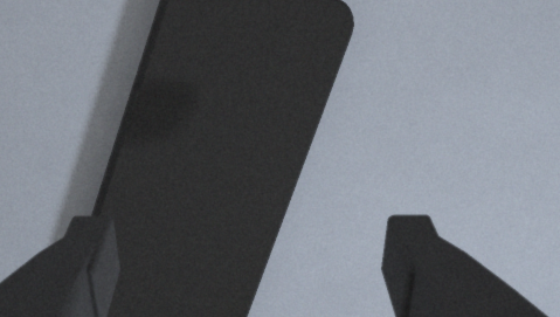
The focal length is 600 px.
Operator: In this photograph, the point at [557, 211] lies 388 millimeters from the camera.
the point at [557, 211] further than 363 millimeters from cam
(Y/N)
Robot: Y.
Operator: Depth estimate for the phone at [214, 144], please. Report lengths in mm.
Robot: 293 millimeters.
